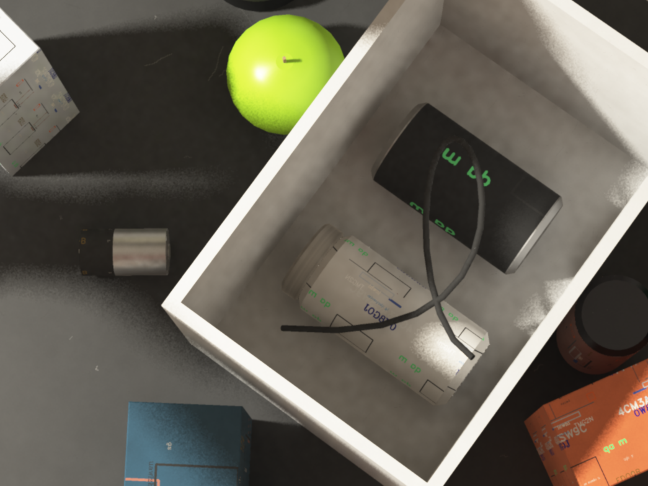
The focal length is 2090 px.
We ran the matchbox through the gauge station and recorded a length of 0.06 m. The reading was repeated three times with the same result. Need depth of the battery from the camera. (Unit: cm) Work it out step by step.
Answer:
Physical size: about 6.3 cm
Edges: (79, 252), (170, 251)
Size in the image = sqrt((170 - 79)^2 + (252 - 251)^2) = 91 px
Distance from the camera = focal length * physical size / size in the image = 2090 * 6.3 / 91 = 144.7 cm
